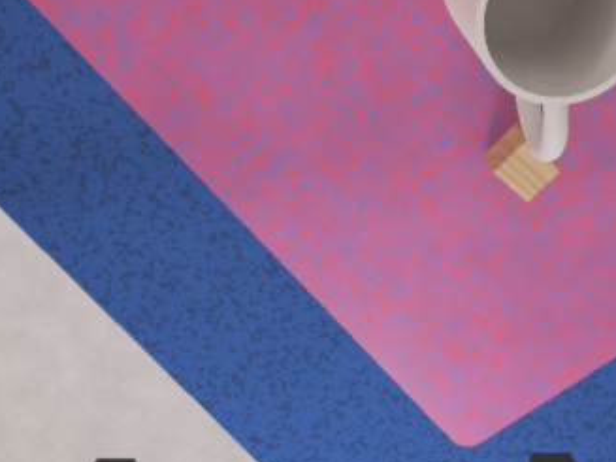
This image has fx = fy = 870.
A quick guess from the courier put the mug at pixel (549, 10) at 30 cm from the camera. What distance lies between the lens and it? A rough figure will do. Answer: The mug at pixel (549, 10) sits 41 cm from the camera.
